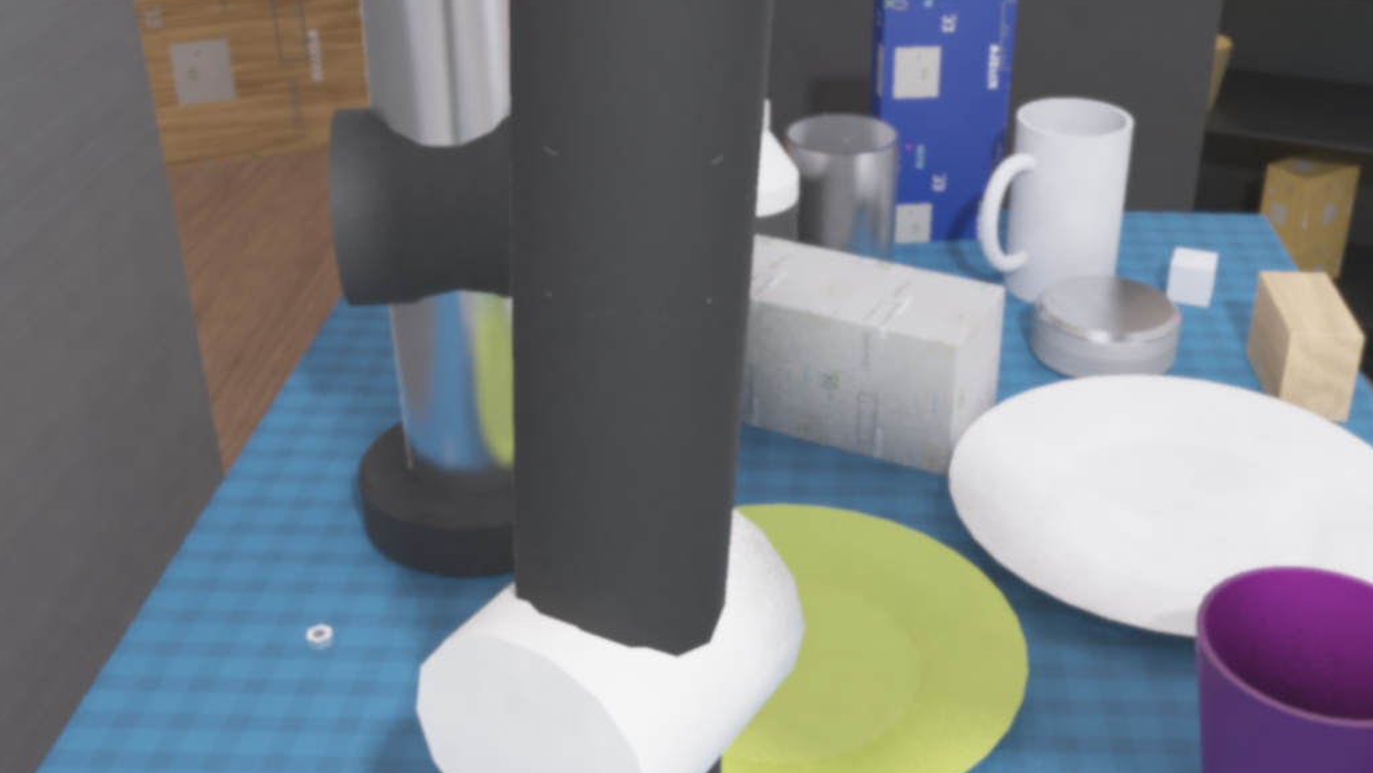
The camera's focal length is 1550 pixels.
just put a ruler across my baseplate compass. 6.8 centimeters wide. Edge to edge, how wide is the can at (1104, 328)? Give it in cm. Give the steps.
Depth ~ 89.9 cm
Edges: (1033, 327), (1178, 327)
Apparent size = 1178 - 1033 = 145 px
Physical size = depth * apparent size / focal length = 89.9 * 145 / 1550 = 8.4 cm
